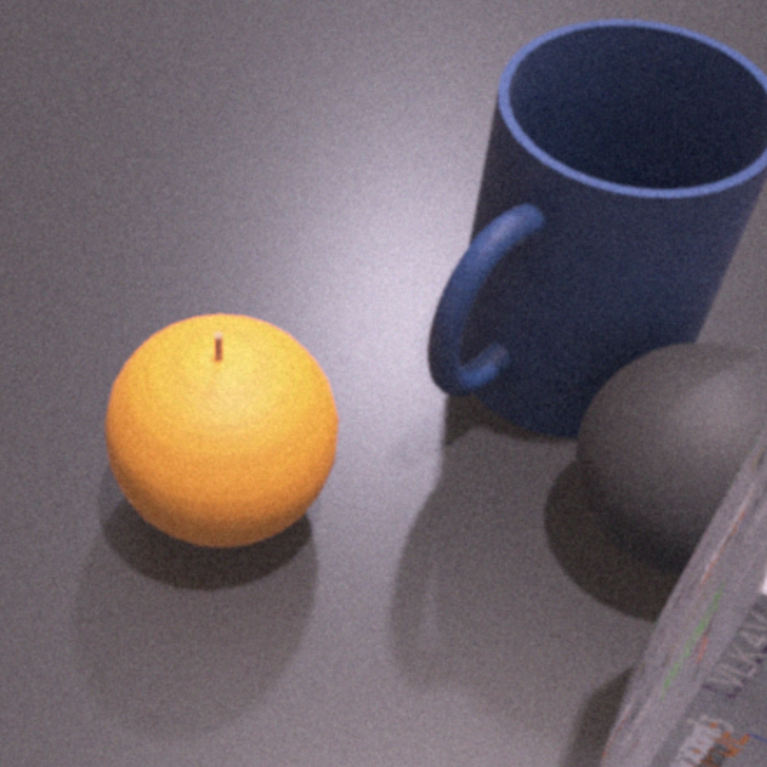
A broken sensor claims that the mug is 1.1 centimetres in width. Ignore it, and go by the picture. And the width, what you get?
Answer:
Approximately 8.1 centimetres.
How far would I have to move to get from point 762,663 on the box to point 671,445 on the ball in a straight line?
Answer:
Approximately 15.1 centimetres.
